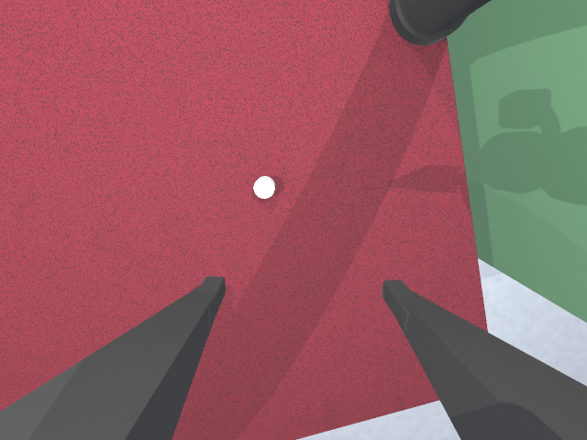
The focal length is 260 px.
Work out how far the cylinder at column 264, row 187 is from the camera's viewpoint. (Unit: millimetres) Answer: 336 mm.
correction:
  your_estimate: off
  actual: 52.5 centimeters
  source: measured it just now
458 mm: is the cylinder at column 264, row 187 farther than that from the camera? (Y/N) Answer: Y.
